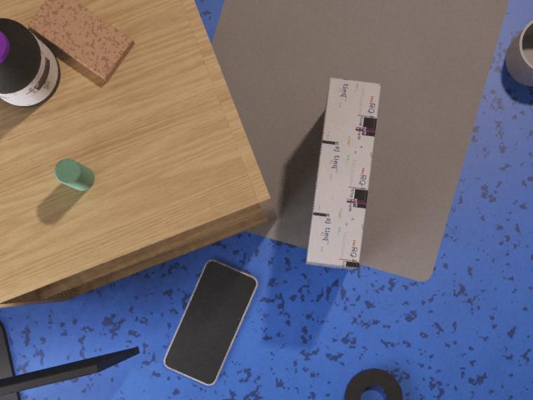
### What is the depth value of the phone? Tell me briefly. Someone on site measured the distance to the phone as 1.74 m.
1.74 m.

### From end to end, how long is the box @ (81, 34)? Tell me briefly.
0.09 m.

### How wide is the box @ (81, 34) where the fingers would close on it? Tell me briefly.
0.04 m wide.

